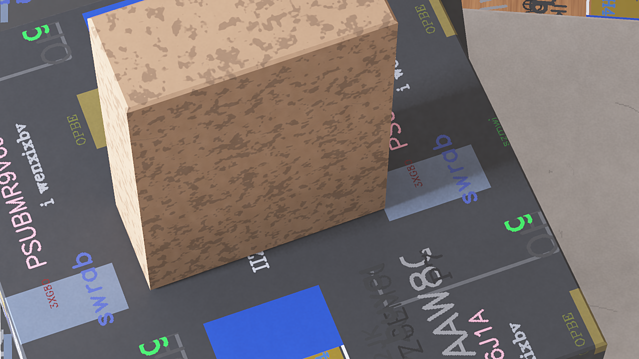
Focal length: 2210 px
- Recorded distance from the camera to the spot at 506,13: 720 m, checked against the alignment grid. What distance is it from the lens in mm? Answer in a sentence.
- About 720 mm, going by the photo. Is 720 m a typo?
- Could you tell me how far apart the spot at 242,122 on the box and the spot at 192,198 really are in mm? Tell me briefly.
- Approximately 33 mm.
